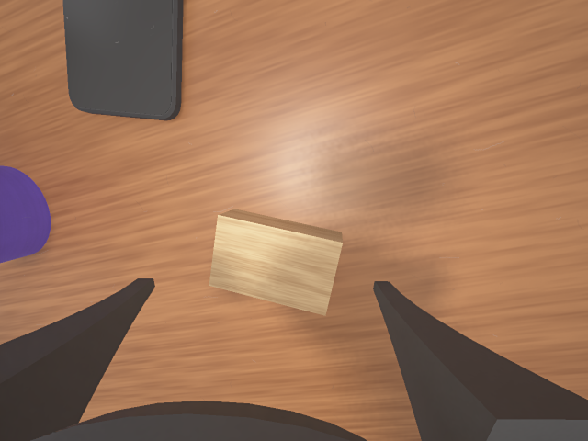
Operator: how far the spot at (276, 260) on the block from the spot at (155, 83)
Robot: ~4.8 inches
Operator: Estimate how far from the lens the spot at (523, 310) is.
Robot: 5.6 inches from the camera.
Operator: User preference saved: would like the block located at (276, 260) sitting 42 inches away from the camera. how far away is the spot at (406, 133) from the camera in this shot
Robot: 5.4 inches from the camera.
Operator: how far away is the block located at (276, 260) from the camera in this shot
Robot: 5.4 inches.
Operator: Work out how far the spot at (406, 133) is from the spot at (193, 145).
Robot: Straight line: 4.9 inches.
